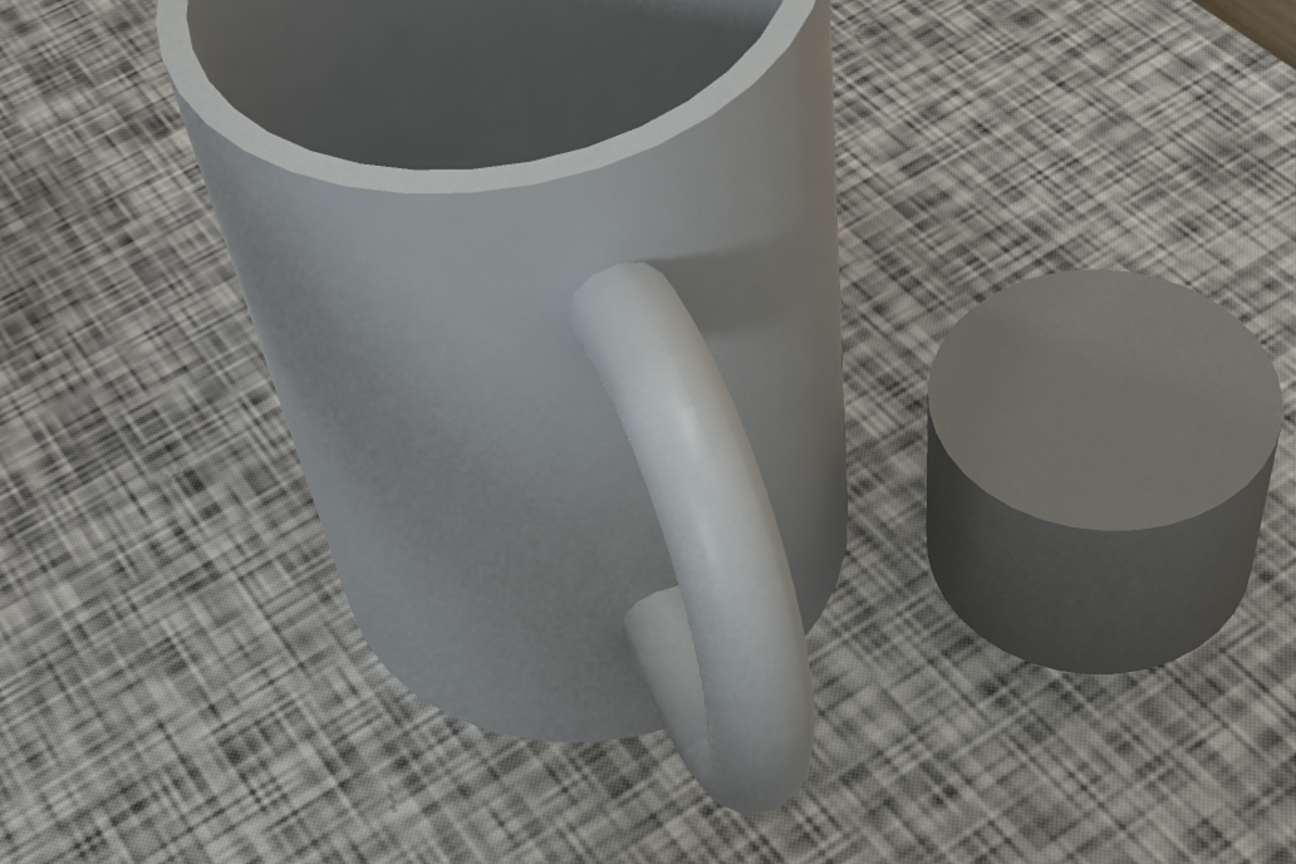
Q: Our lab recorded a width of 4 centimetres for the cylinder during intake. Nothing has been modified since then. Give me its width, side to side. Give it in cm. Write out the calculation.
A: Real span = 4.0 cm (as stated)
No estimate is needed, so the answer is 4.0 cm.
